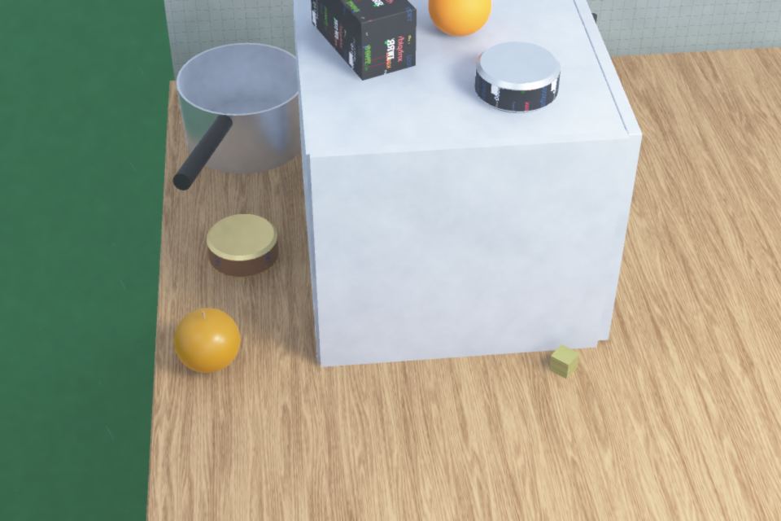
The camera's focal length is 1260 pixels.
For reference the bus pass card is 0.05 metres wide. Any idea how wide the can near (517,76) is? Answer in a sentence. The span of the can near (517,76) from edge to edge is 0.08 metres.
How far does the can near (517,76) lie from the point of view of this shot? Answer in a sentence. In camera coordinates, the can near (517,76) has a depth of 1.24 metres.
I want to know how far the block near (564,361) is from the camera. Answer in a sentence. The camera sees the block near (564,361) at a depth of 1.37 metres.
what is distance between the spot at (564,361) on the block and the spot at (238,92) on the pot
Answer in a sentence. The Euclidean distance from the spot at (564,361) on the block to the spot at (238,92) on the pot measures 0.66 metres.
